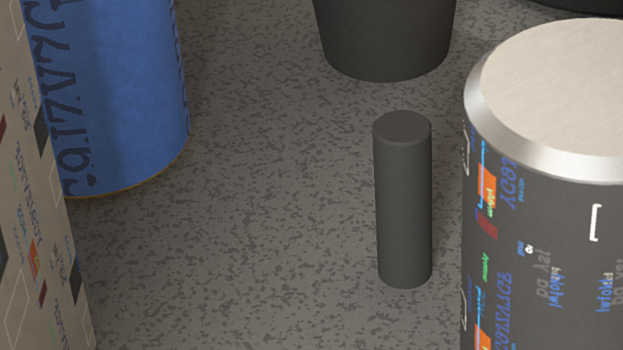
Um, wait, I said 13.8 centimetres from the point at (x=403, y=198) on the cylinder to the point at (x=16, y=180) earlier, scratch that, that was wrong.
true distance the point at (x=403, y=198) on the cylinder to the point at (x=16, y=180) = 12.8 centimetres
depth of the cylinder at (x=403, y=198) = 43.6 centimetres
